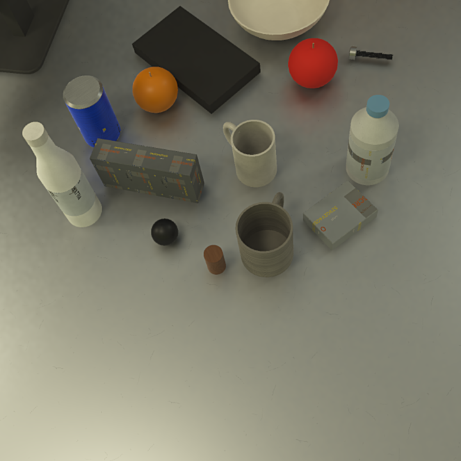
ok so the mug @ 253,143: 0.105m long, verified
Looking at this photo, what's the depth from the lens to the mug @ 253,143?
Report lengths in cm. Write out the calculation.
True span = 10.5 cm, as given
Opposite edges: (247, 120), (253, 186)
Span in the image = √((253 - 247)² + (186 - 120)²) = 66 px
Focal length ≈ 650 px
Distance from the camera = focal length × true span / span in the image = 650 × 10.5 / 66 = 103.4 cm
